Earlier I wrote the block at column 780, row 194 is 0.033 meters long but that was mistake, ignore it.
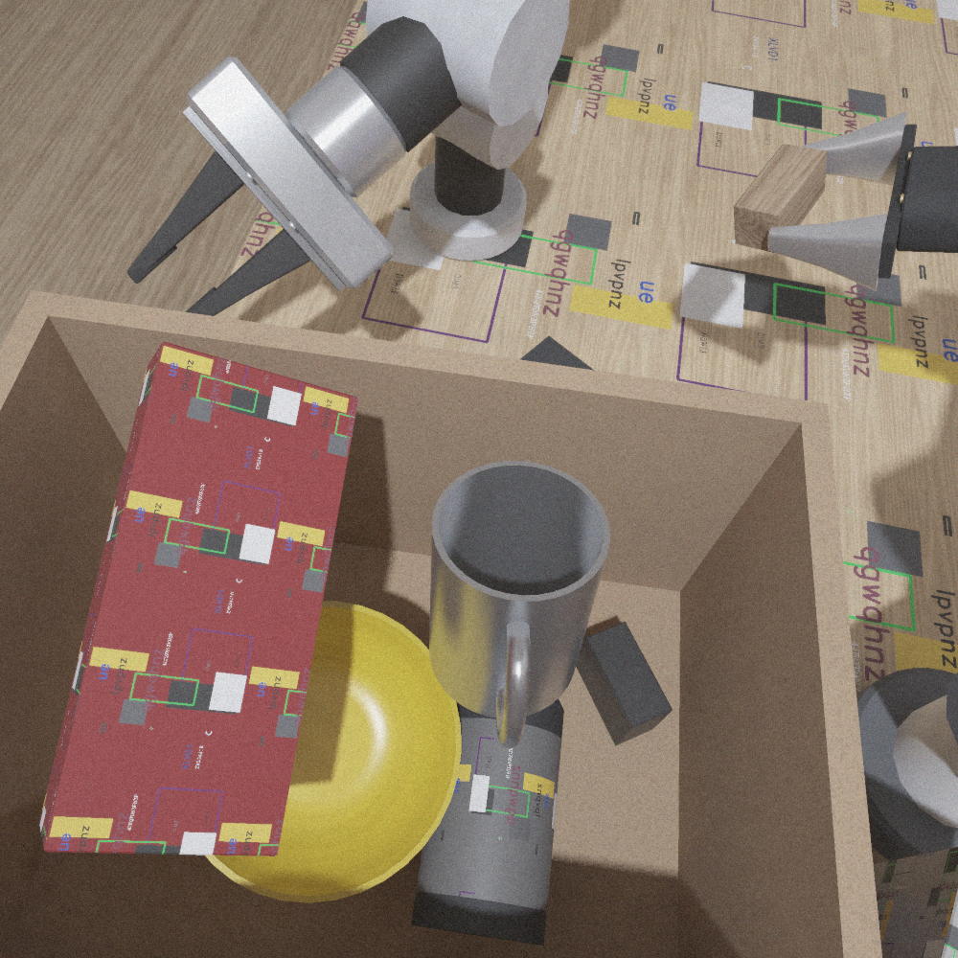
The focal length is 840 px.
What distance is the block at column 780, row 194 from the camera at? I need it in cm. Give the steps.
Physical span: about 6.4 cm
Opposite edges: (743, 244), (818, 149)
Apparent span = sqrt((818 - 743)^2 + (244 - 149)^2) = 121 px
Depth = focal length * physical span / apparent span = 840 * 6.4 / 121 = 44.4 cm
